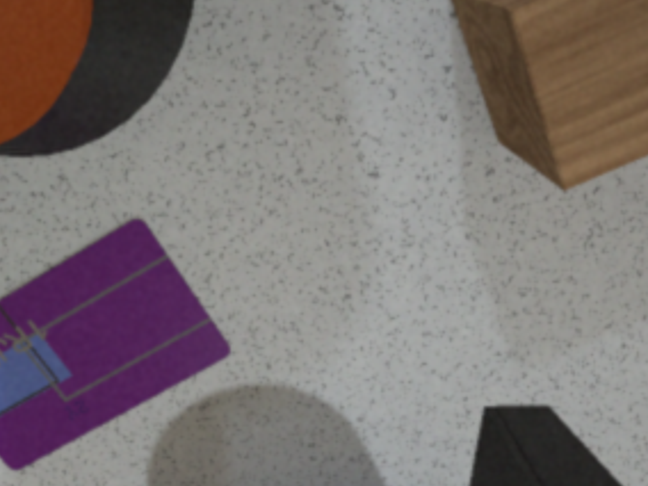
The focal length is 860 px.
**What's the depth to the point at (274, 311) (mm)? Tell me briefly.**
Roughly 264 millimetres.

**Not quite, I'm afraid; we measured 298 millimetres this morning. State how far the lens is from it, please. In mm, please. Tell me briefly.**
Depth: 298 millimetres.

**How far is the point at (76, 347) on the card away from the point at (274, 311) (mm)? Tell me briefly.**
71 millimetres

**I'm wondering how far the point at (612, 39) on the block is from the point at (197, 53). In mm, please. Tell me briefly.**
Straight line: 112 millimetres.

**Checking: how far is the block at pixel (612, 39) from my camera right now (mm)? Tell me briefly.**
It's 229 millimetres away.

